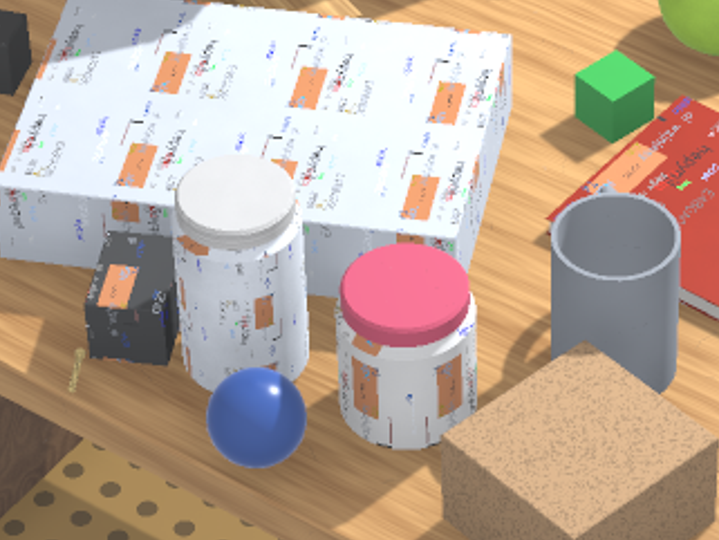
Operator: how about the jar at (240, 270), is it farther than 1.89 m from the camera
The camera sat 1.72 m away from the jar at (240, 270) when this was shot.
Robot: No.
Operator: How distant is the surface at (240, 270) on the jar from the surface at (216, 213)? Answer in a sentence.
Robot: I get 0.03 m.
